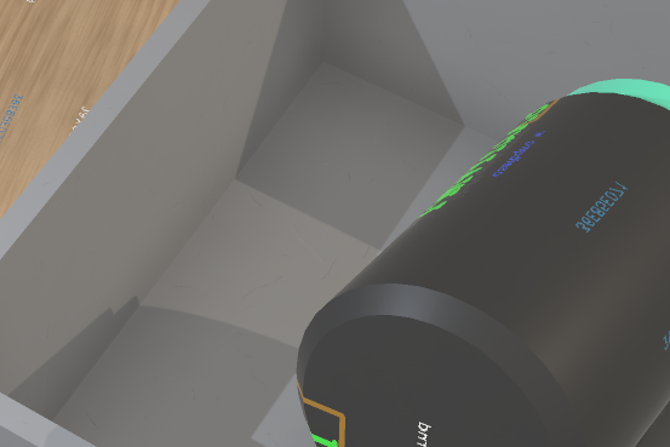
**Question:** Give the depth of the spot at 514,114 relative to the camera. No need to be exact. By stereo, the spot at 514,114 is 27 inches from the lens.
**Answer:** It's 27 inches, as stated.

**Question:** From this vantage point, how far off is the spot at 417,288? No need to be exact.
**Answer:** The depth is 18 inches.

